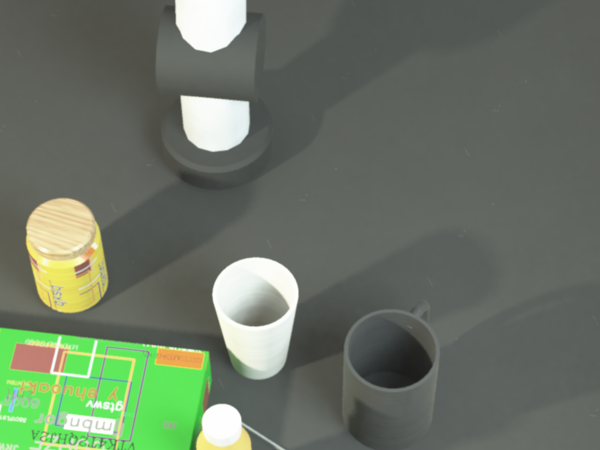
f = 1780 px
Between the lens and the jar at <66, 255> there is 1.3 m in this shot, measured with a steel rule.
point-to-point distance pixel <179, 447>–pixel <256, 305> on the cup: 0.13 m
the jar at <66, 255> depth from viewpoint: 1.3 m
